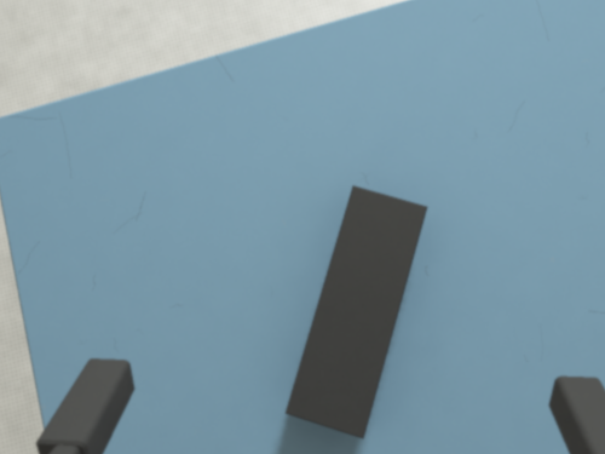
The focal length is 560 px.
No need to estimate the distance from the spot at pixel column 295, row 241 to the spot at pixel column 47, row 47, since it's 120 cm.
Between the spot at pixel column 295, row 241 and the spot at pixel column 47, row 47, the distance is 120 cm.
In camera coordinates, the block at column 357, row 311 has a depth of 28.7 cm.
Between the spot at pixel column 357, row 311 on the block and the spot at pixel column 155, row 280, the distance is 12 cm.
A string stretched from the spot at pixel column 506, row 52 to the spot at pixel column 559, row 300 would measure 14.9 cm.
